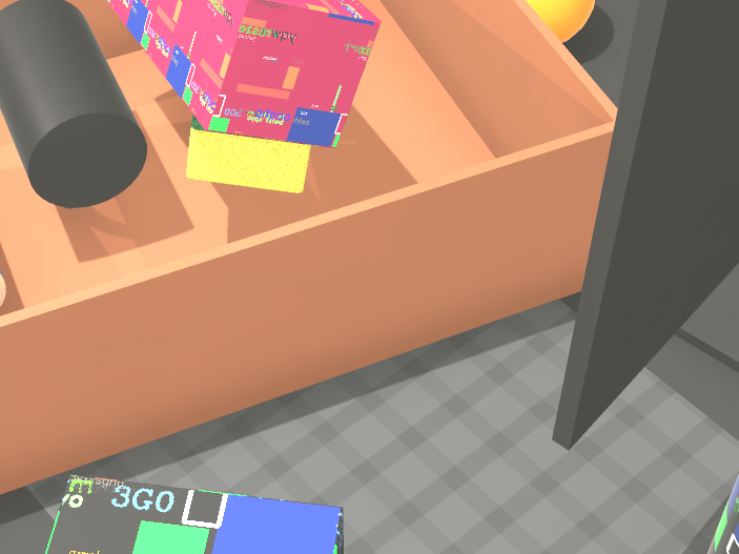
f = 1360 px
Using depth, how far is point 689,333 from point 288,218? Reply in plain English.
They're about 23.4 centimeters apart.
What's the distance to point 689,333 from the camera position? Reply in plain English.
About 73.2 centimeters from the camera.
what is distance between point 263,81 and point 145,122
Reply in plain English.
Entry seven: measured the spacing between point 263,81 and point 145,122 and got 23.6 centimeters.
23.6 centimeters, going by the figure you gave.
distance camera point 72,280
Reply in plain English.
It's 75.9 centimeters away.
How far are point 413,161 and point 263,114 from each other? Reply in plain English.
I get 20.3 centimeters.
